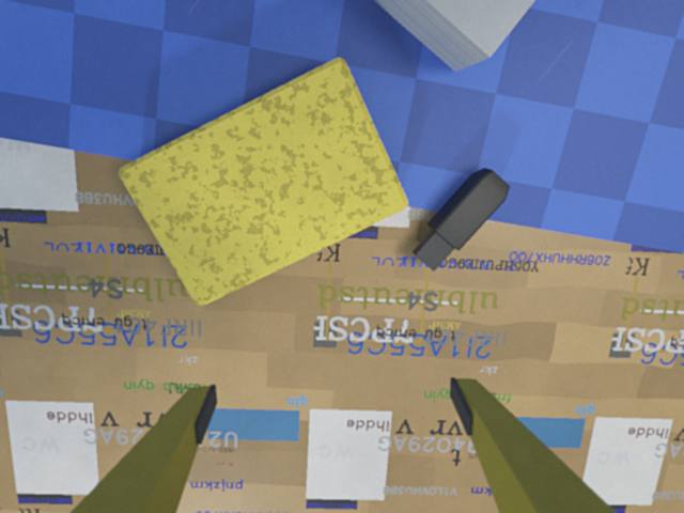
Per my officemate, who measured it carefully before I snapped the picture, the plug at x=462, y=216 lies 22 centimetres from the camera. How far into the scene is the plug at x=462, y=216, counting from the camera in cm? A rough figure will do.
22 centimetres
